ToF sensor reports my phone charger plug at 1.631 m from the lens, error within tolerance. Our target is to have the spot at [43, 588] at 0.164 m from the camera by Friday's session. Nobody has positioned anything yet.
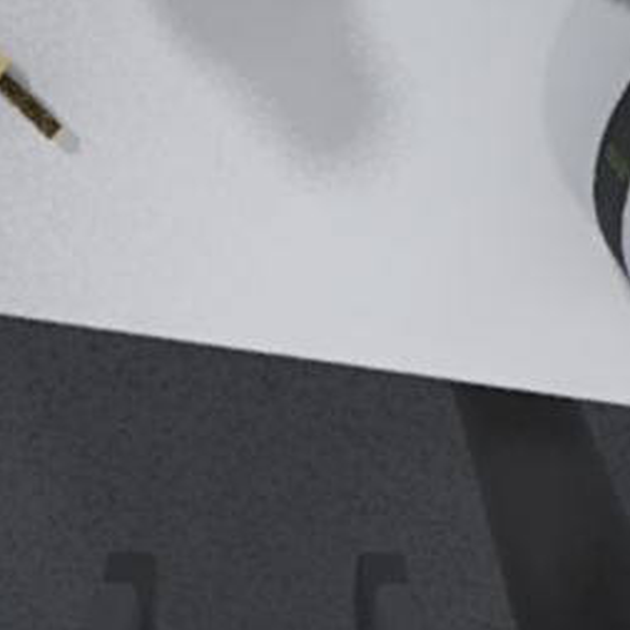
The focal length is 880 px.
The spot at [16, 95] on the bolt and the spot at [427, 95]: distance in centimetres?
10
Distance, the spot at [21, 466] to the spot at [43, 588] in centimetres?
24.8
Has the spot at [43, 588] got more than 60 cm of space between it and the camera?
Yes.
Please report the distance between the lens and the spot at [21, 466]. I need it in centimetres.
116.7
